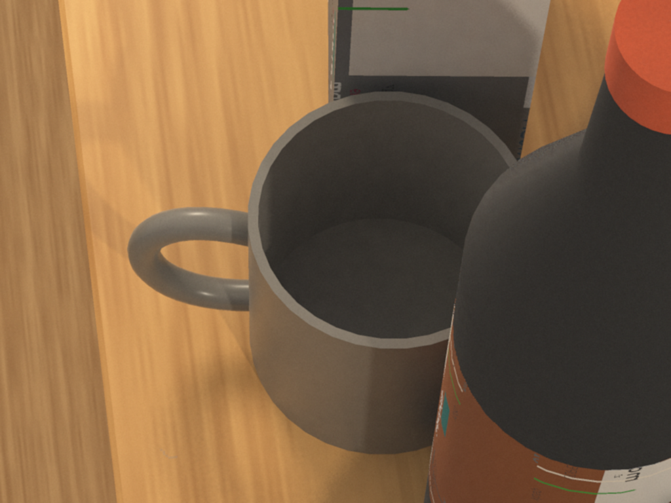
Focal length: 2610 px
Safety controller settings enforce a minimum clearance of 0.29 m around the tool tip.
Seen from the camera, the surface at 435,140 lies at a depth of 0.78 m.
